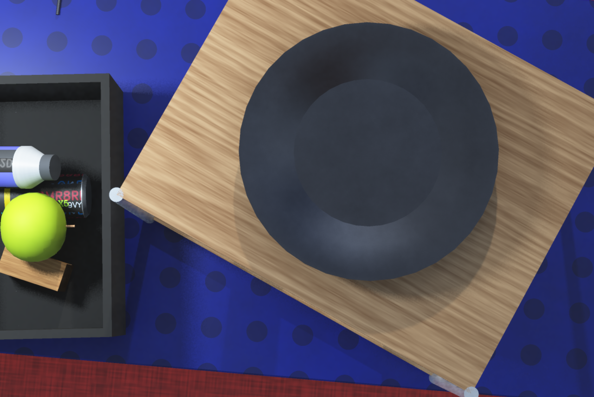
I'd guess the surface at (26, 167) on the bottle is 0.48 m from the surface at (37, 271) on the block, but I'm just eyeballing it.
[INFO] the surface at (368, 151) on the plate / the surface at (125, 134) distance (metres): 0.42
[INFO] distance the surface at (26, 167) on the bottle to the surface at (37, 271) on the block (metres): 0.13
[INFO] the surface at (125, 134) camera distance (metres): 1.52
